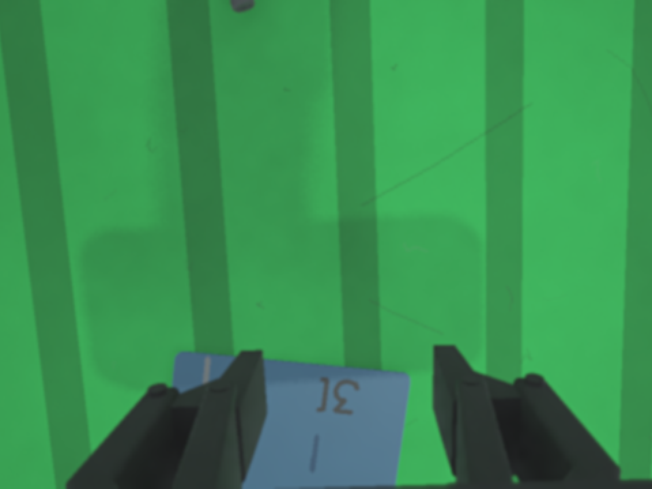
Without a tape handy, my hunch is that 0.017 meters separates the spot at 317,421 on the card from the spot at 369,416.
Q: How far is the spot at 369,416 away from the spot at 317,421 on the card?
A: 0.019 meters.
